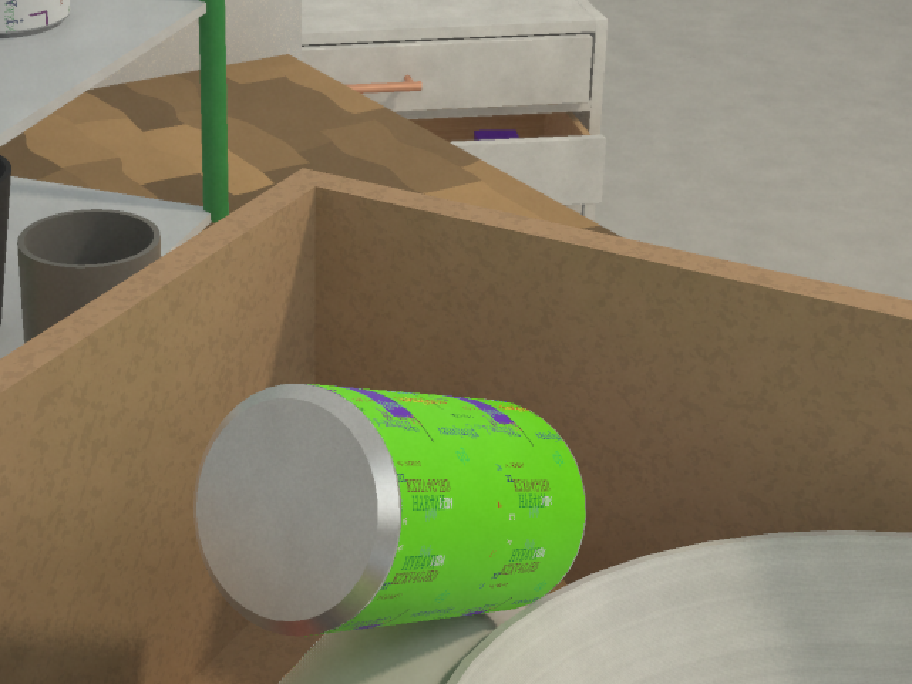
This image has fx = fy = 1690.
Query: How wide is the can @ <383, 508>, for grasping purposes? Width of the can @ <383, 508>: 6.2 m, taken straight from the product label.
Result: About 6.2 cm, going by the photo. Is 6.2 m a typo?
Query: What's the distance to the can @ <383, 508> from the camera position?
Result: About 43.2 cm.
